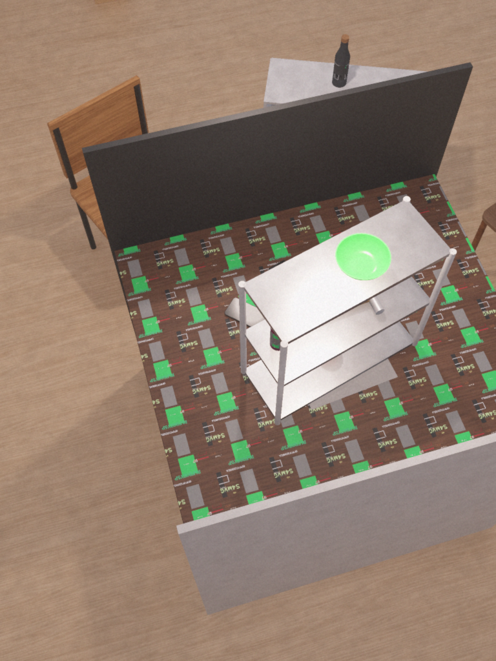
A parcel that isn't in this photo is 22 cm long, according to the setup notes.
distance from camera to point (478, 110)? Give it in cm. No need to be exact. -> approx. 411 cm
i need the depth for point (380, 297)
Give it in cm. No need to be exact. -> approx. 216 cm
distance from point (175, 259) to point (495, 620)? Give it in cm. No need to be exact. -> approx. 182 cm
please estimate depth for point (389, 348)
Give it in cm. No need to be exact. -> approx. 236 cm
